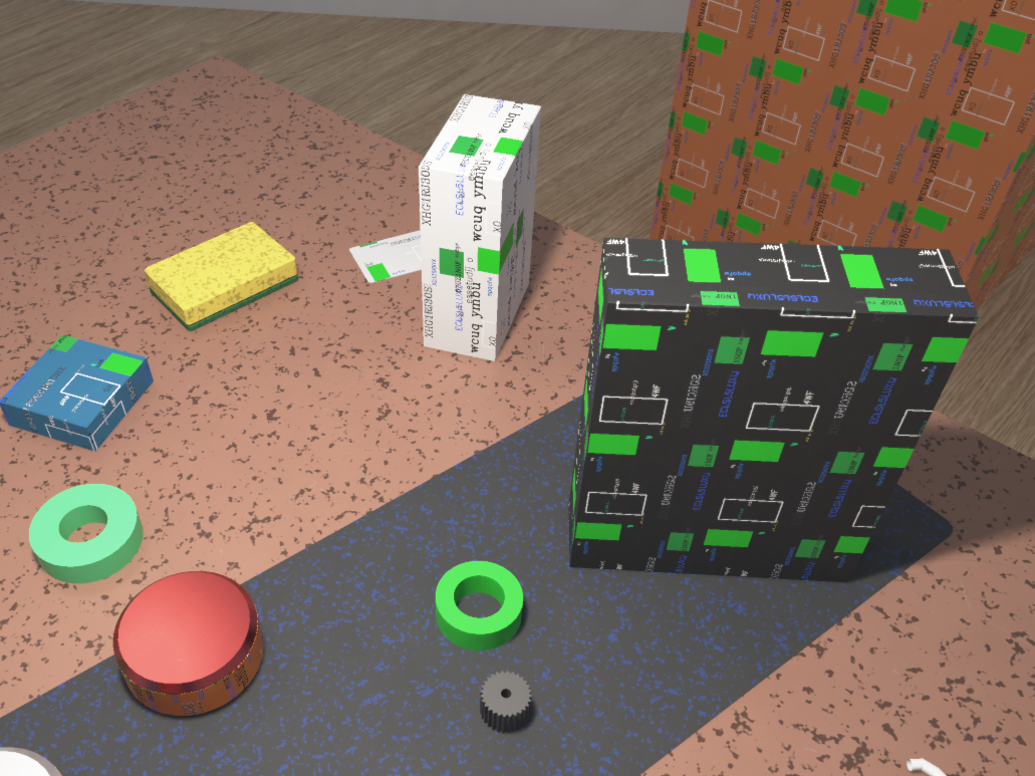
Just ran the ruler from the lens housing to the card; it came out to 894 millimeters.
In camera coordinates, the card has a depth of 894 millimeters.
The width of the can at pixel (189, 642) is 83 millimeters.
